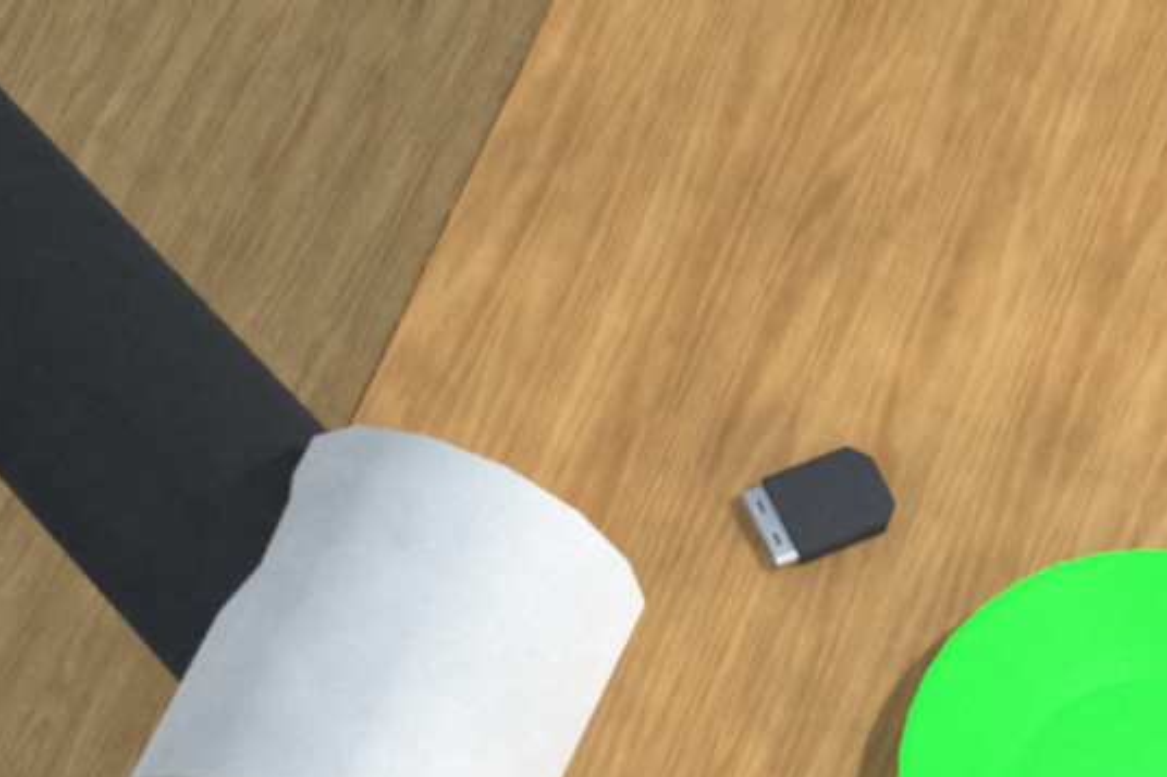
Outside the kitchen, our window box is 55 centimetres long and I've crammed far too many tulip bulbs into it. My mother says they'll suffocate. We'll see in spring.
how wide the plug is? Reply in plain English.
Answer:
Roughly 3.1 centimetres.
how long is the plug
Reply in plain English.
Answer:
4.4 centimetres end to end.
